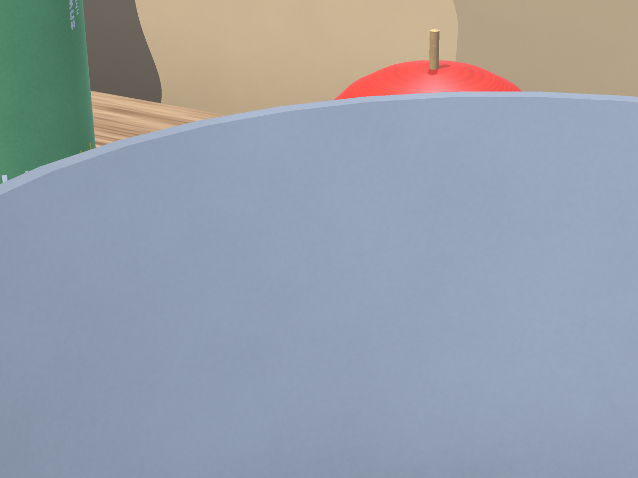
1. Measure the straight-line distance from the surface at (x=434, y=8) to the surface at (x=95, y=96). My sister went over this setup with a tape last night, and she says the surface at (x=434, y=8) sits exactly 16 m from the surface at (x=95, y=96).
About 16 cm, going by the photo. Is 16 m a typo?
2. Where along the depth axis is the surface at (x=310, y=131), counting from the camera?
21.7 cm
